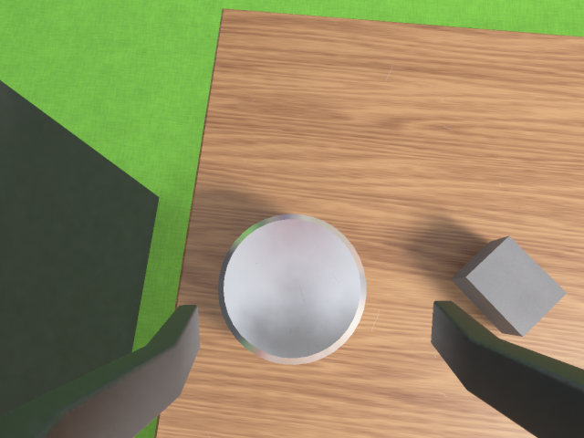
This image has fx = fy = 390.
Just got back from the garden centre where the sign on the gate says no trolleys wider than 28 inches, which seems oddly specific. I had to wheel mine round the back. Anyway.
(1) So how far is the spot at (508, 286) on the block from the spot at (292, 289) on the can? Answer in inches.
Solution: ~5 inches.
